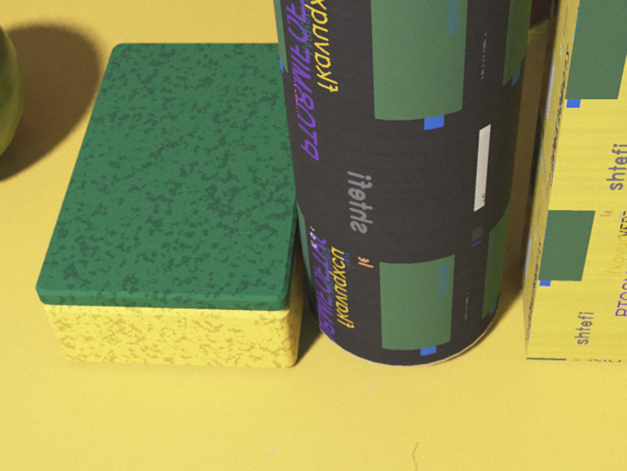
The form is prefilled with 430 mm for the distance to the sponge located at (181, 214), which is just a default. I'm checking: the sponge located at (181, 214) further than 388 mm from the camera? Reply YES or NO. NO
